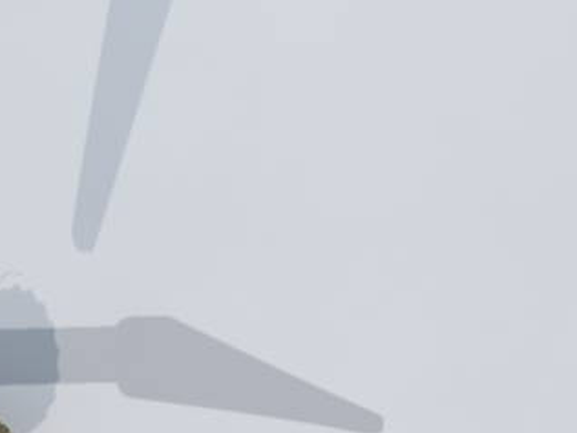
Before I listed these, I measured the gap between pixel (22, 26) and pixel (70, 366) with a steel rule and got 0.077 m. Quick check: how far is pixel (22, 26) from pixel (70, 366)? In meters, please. 0.077 m
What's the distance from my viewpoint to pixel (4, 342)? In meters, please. 0.18 m
